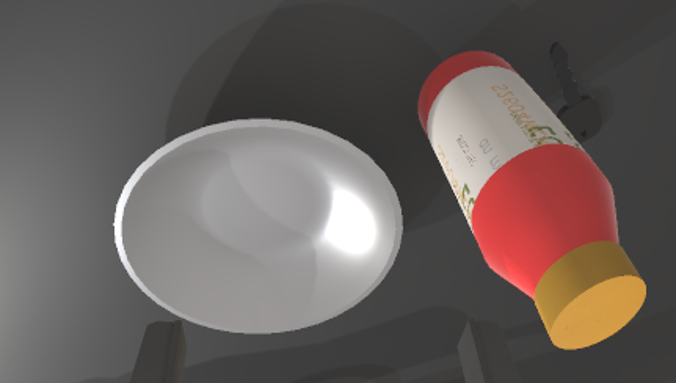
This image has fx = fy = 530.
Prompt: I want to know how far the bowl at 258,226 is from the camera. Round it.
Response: 10 inches

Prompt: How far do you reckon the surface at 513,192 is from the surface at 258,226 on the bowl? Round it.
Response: 5 inches

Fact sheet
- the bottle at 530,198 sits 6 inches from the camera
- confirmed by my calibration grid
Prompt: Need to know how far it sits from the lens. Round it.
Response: 6 inches

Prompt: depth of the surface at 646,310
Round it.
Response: 15 inches

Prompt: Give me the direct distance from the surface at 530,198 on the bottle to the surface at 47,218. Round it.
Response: 9 inches

